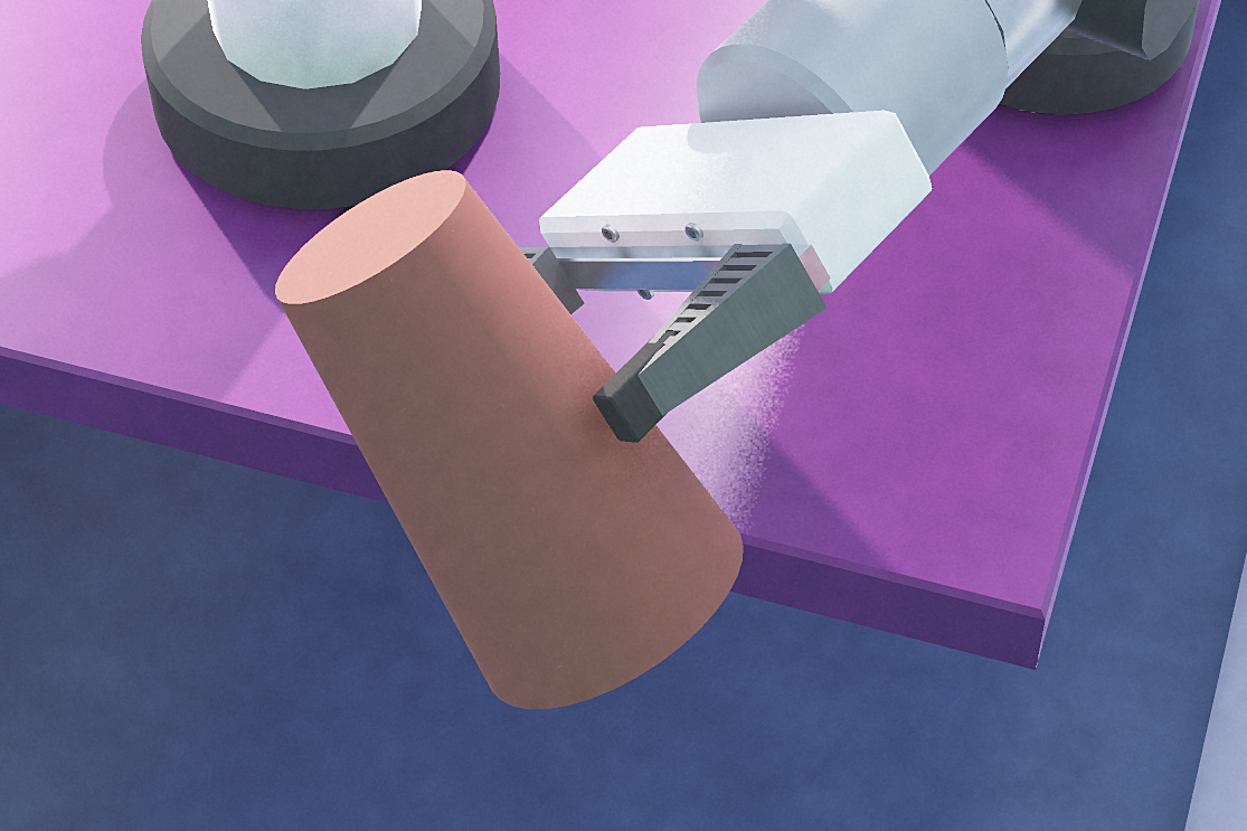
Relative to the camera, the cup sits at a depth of 588 millimeters.
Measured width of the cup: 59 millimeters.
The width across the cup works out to 59 millimeters.
